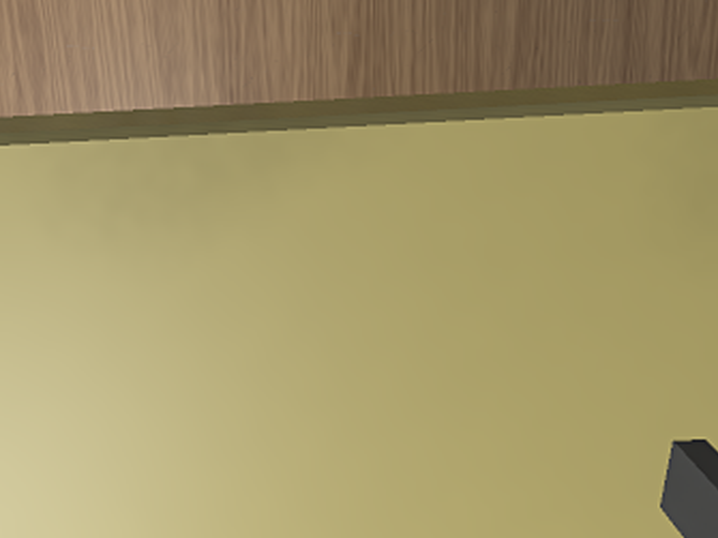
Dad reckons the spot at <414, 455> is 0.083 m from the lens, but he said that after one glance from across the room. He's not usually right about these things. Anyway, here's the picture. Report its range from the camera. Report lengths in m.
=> 0.171
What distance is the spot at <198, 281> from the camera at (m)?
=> 0.151
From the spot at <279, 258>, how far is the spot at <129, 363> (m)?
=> 0.037
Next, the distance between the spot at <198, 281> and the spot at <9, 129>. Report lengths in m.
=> 0.046
